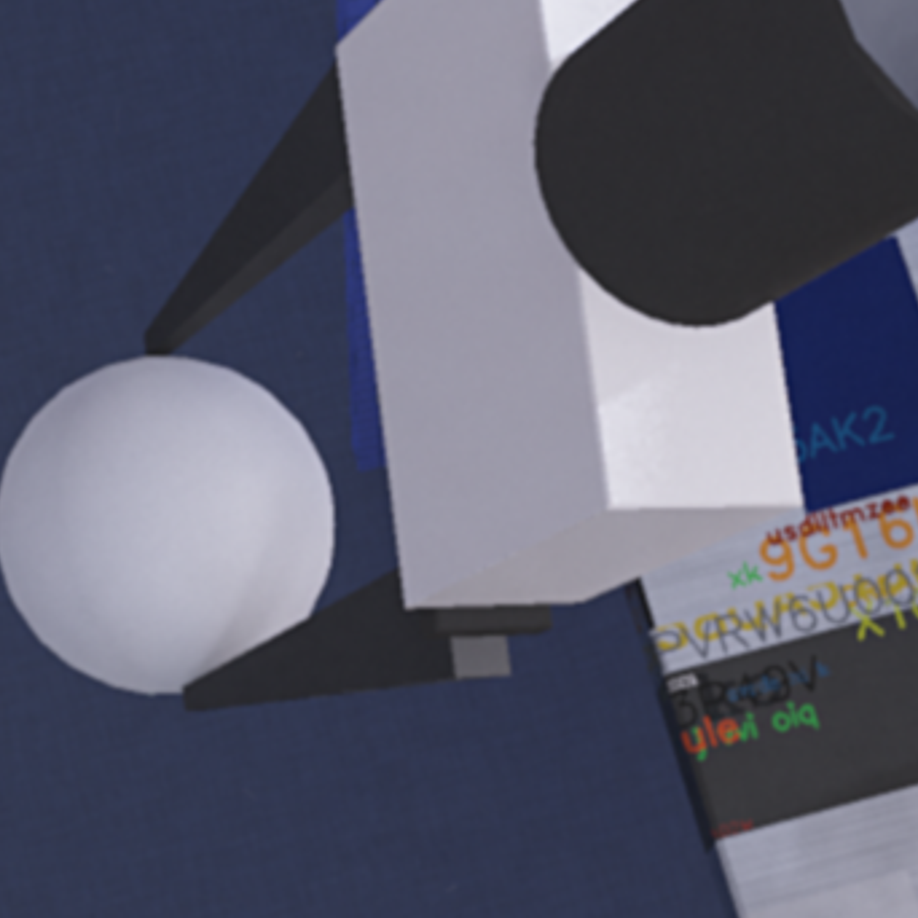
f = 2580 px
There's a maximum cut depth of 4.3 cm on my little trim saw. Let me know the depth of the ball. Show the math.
Real size ≈ 6.5 cm
Opposite edges: (15, 603), (304, 432)
Size in pixels = √((304 - 15)² + (603 - 432)²) = 336 px
Distance from the camera = focal length × real size / size in pixels = 2580 × 6.5 / 336 = 49.9 cm
